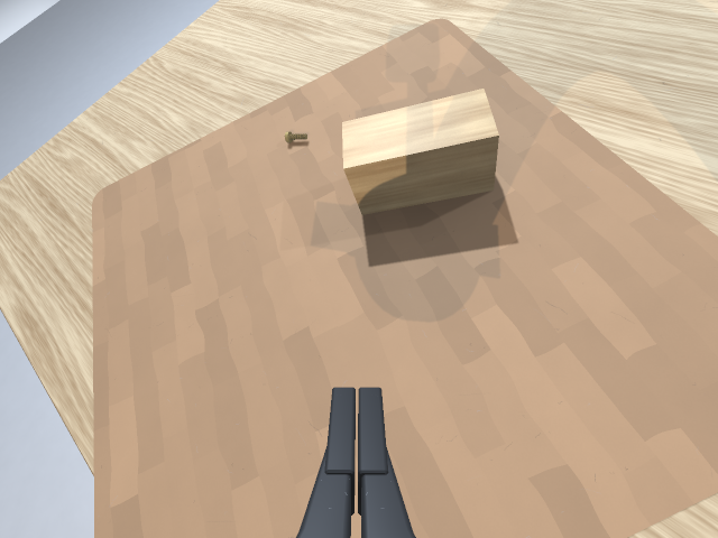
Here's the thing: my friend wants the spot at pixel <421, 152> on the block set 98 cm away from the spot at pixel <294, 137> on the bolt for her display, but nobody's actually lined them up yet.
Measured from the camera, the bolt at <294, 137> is 33 cm away.
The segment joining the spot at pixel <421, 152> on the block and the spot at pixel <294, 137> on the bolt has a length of 15 cm.
